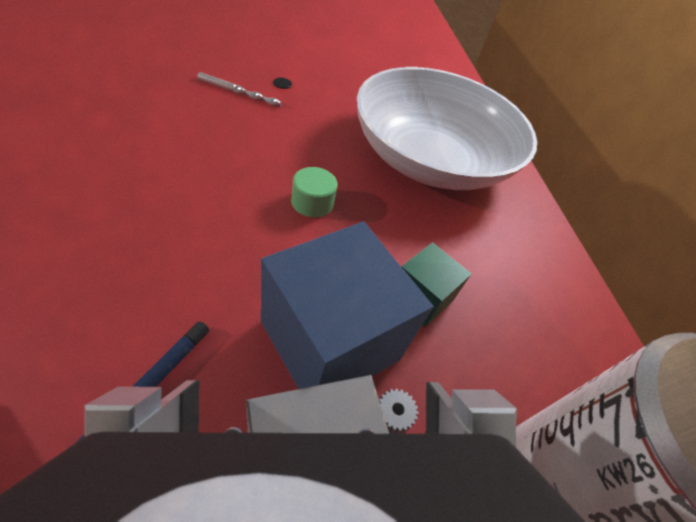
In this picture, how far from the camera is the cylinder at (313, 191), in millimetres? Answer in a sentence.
The distance from the camera to the cylinder at (313, 191) is 285 mm.

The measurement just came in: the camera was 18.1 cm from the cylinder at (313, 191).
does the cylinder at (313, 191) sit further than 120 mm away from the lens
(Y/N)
Y

